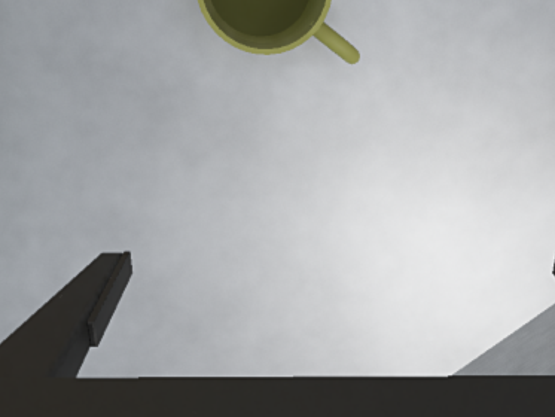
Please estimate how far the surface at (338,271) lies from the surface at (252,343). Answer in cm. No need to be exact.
about 9 centimeters

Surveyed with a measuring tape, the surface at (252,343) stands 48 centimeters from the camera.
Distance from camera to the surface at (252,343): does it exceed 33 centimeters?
yes

